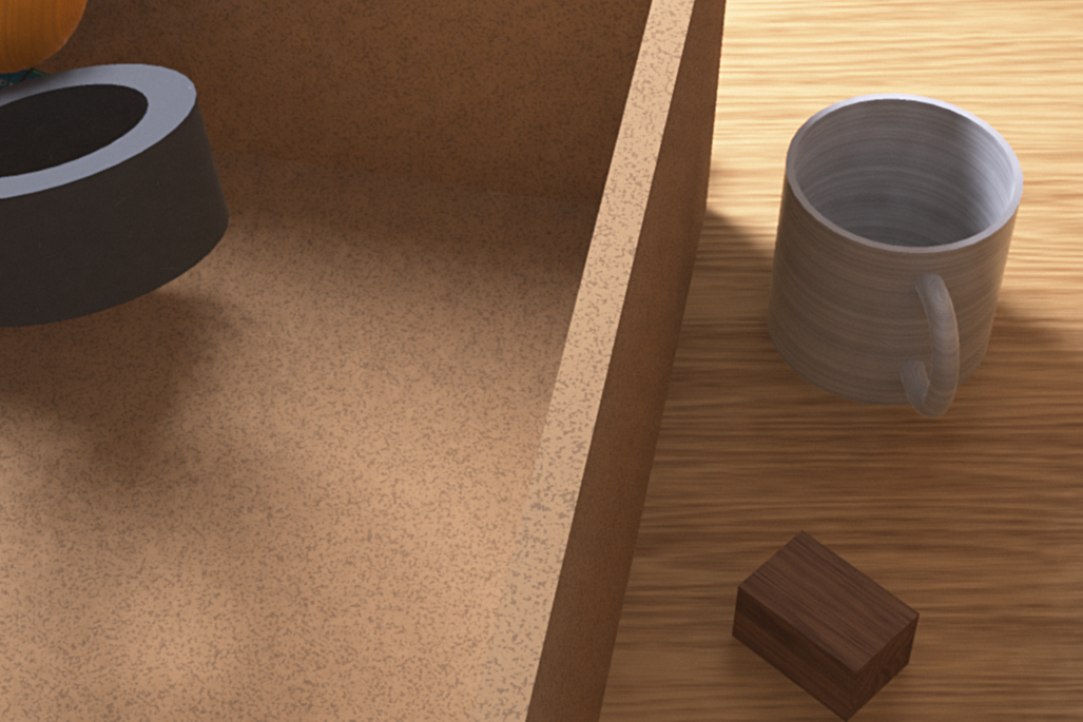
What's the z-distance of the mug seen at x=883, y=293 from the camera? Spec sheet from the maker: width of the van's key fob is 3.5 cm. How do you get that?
Real size ≈ 8.7 cm
Endpoints: (777, 224), (1003, 274)
Size in pixels = √((1003 − 777)² + (274 − 224)²) = 231 px
Focal length ≈ 2420 px
Distance from the camera = focal length × real size / size in pixels = 2420 × 8.7 / 231 = 91.1 cm
